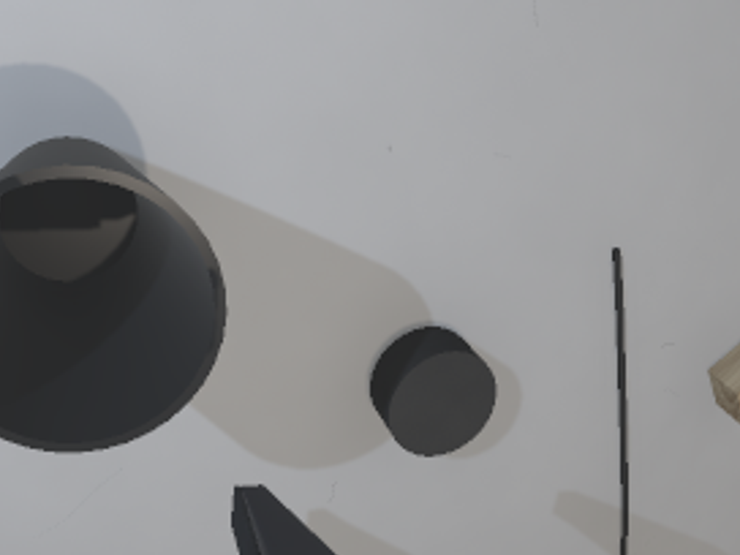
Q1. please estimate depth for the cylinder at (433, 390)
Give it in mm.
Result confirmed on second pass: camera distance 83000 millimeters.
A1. Roughly 318 millimeters. The 83000 millimeters figure must have the wrong number or unit.

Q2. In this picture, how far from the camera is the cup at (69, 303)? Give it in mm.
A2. 260 millimeters.

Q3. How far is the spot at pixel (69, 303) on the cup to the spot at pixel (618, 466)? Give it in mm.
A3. 281 millimeters.

